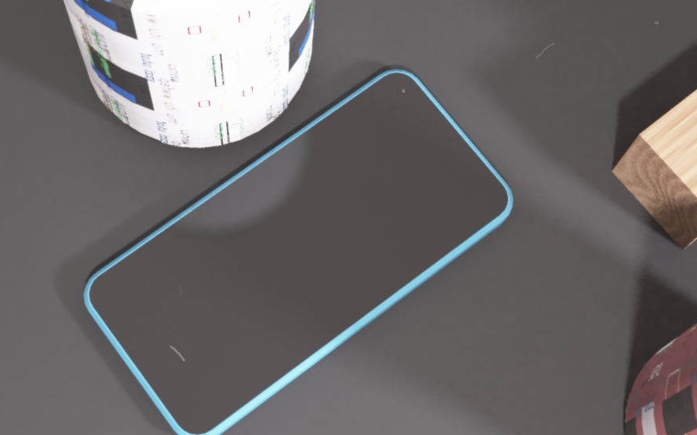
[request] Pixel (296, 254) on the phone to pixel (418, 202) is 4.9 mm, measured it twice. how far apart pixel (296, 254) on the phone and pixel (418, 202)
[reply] That 4.9 mm doesn't fit this picture. I'd estimate 4.9 cm.
